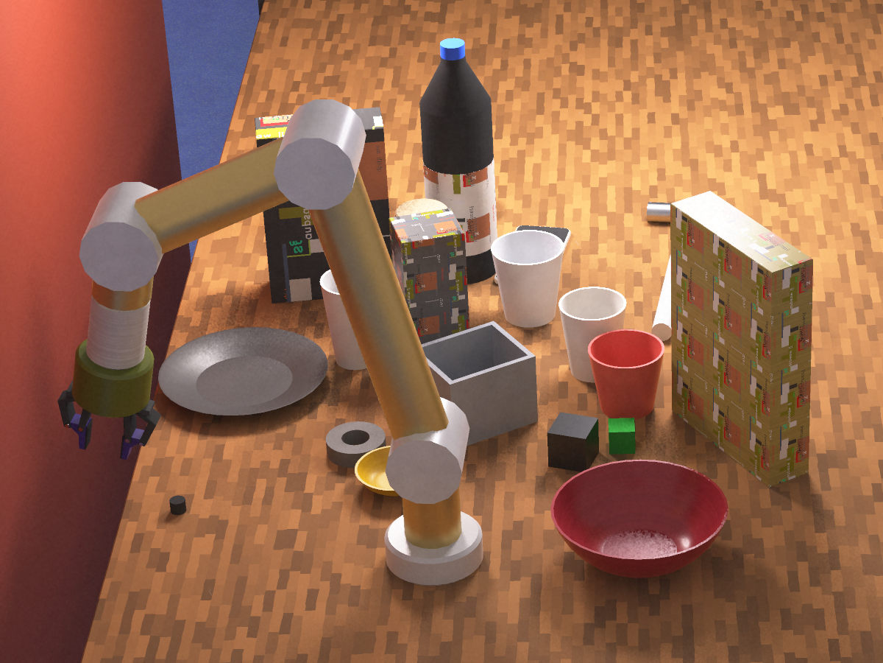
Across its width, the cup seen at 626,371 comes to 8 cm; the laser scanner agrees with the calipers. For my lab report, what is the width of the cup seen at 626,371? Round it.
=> 8 cm.
